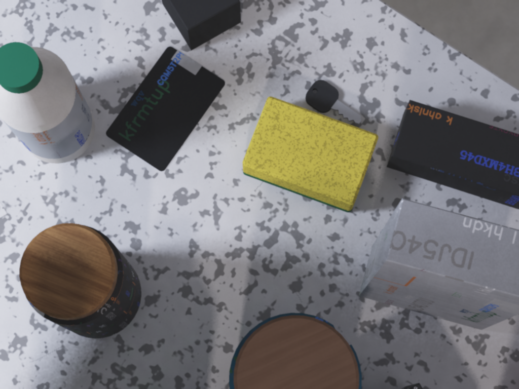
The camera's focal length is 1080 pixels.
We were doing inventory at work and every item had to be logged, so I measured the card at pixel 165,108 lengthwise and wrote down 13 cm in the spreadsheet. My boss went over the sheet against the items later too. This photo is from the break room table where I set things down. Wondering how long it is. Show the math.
True span = 13.0 cm (from the question)
Answer: 13.0 cm
